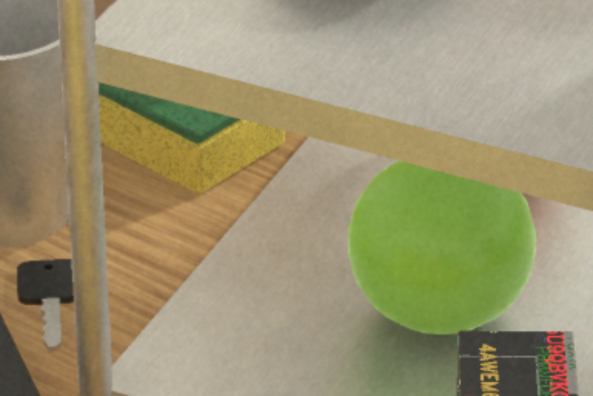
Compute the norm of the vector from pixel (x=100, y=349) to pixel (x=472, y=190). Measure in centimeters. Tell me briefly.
Going straight from pixel (x=100, y=349) to pixel (x=472, y=190) covers 16 centimetres.
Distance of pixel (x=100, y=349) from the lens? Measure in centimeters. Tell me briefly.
The distance from the camera to pixel (x=100, y=349) is 126.3 centimetres.
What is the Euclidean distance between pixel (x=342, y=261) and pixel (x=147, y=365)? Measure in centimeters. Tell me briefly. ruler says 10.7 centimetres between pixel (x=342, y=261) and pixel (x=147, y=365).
Going straight from pixel (x=342, y=261) to pixel (x=147, y=365) covers 10.7 centimetres.
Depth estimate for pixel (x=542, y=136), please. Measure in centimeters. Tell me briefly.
The range from the camera to pixel (x=542, y=136) is 113 centimetres.
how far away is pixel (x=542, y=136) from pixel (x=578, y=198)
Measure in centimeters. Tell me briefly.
The direct distance between pixel (x=578, y=198) and pixel (x=542, y=136) works out to 2.6 centimetres.
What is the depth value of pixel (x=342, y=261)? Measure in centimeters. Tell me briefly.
The z-distance from the camera to pixel (x=342, y=261) is 134.7 centimetres.
